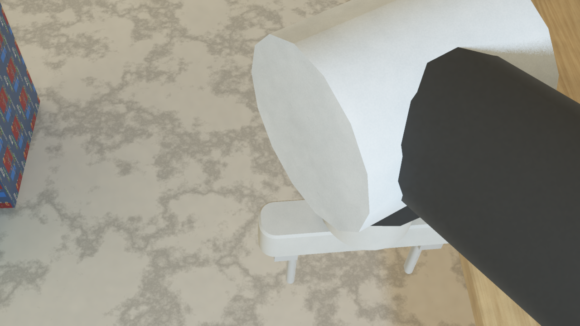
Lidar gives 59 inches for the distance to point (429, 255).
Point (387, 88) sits 12 inches from the camera.
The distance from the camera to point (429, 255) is 59 inches.
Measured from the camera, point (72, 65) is 73.4 inches away.
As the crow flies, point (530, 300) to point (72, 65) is 69.5 inches.
